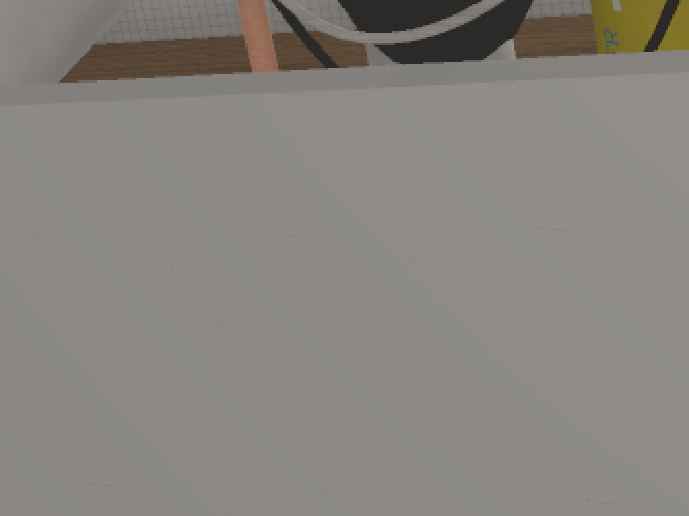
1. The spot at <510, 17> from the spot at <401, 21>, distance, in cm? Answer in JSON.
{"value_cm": 6}
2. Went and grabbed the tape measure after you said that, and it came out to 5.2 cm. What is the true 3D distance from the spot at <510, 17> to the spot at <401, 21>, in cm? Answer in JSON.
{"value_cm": 5.2}
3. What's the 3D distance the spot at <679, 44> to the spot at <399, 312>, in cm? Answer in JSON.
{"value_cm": 57}
